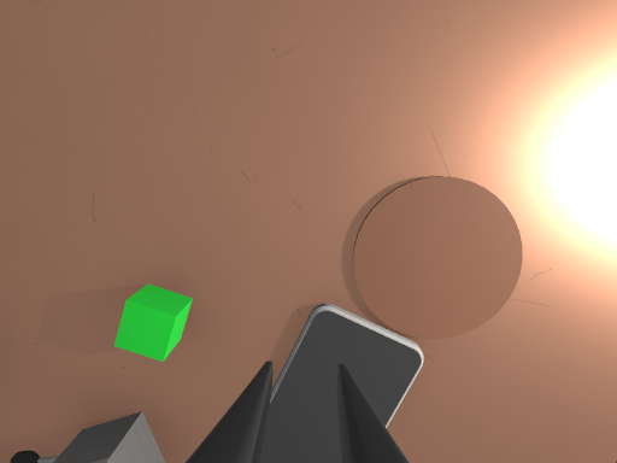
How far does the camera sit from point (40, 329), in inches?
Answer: 9.8 inches
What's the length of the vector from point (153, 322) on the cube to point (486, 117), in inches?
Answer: 8.2 inches
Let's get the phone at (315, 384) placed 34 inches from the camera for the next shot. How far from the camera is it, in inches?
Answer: 9.4 inches
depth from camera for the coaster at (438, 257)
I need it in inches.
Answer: 8.9 inches
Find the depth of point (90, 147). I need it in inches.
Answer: 8.9 inches
